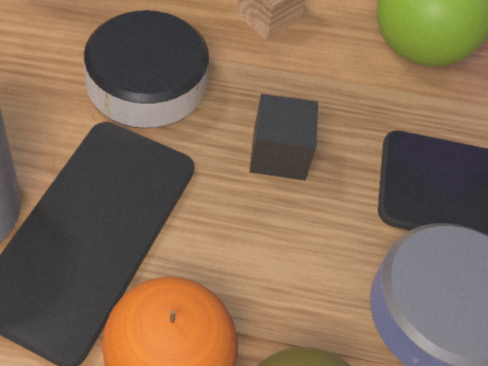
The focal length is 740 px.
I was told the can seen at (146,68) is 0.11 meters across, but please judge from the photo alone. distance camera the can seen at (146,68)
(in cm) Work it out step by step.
Physical size ≈ 8.1 cm
Edges: (84, 69), (207, 69)
Apparent size = 207 − 84 = 123 px
Distance from the camera = focal length × physical size / apparent size = 740 × 8.1 / 123 = 48.7 cm
